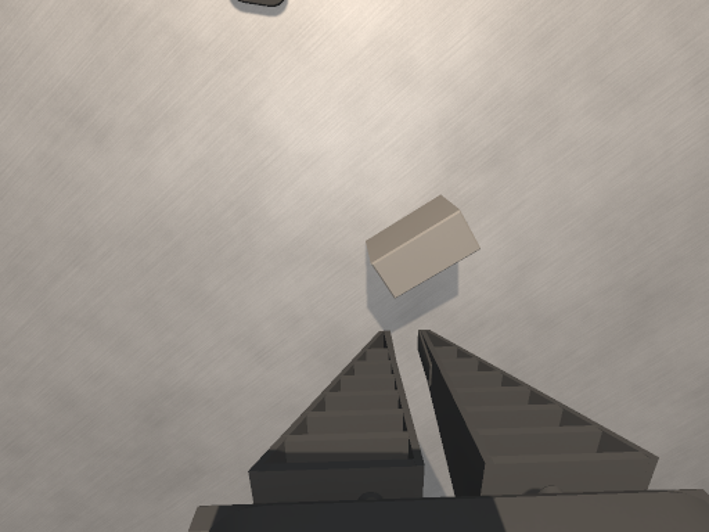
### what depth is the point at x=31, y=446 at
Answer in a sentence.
In camera coordinates, the point at x=31, y=446 has a depth of 259 millimeters.

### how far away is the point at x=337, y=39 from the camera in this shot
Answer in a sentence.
The camera is separated from the point at x=337, y=39 by 178 millimeters.

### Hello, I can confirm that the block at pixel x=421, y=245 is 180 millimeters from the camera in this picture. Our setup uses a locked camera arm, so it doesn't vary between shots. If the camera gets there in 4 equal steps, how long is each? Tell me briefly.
It works out to 45 millimeters.

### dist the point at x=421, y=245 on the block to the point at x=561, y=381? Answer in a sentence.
The direct distance between the point at x=421, y=245 on the block and the point at x=561, y=381 works out to 161 millimeters.

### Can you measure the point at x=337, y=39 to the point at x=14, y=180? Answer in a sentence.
In the real scene, the point at x=337, y=39 and the point at x=14, y=180 are separated by 177 millimeters, point to point.

